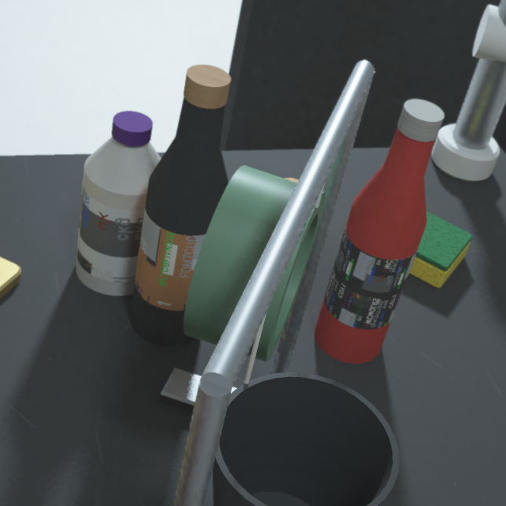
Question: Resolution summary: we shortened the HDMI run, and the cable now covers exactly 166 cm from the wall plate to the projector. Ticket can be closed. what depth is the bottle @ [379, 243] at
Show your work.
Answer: True size ~ 5.8 cm
Edge pixels: (348, 219), (419, 242)
Size in pixels = sqrt((419 - 348)**2 + (242 - 219)**2) = 75 px
Focal length ~ 940 px
Distance = focal length * true size / size in pixels = 940 * 5.8 / 75 = 72.7 cm
